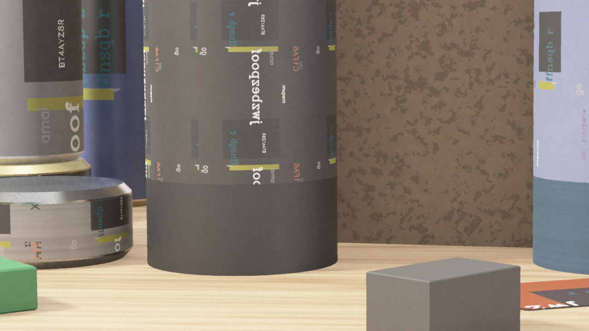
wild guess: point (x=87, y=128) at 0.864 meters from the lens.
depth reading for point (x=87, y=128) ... 0.916 meters
